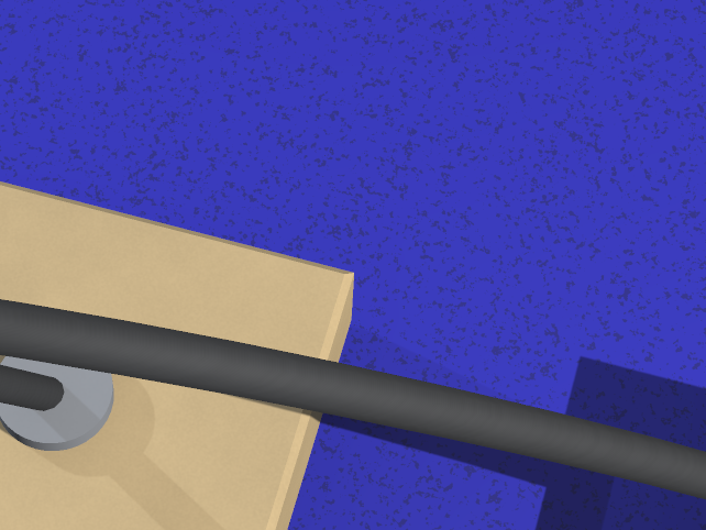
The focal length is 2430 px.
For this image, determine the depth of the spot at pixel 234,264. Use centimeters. 61.1 cm
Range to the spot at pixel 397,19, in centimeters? 68.2 cm
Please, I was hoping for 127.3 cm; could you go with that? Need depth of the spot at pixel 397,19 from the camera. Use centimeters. 68.2 cm
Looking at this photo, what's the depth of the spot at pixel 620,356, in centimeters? 63.8 cm
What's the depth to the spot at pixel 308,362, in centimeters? 39.4 cm
